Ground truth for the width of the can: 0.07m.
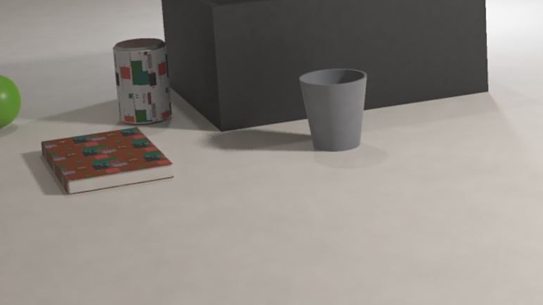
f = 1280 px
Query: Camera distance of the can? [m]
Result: 1.7
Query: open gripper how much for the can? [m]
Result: 0.07
